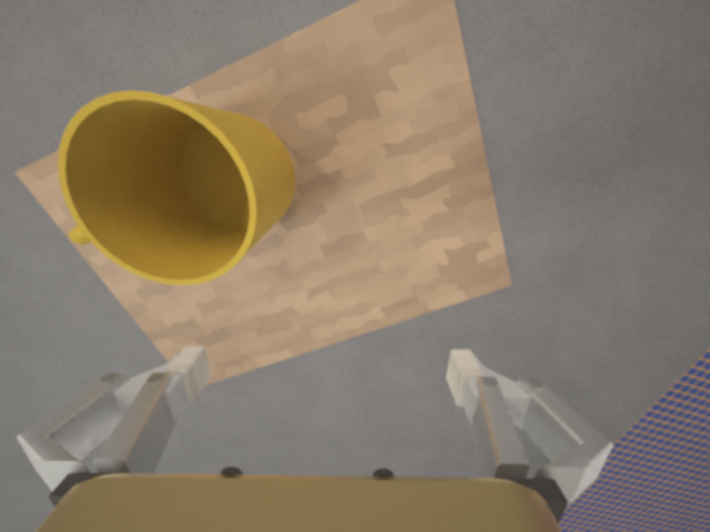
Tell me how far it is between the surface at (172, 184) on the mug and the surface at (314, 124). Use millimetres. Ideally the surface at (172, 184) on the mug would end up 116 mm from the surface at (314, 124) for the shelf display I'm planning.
107 mm
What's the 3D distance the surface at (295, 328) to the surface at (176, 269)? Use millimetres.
136 mm
